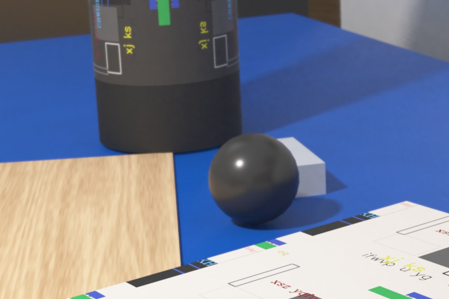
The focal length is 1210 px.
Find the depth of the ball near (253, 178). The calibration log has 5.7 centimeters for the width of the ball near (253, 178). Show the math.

Real size = 5.7 cm (as stated)
Endpoints: (221, 146), (285, 210)
Apparent size = √((285 - 221)² + (210 - 146)²) = 91 px
Distance from the camera = focal length · real size / apparent size = 1210 · 5.7 / 91 = 75.8 cm
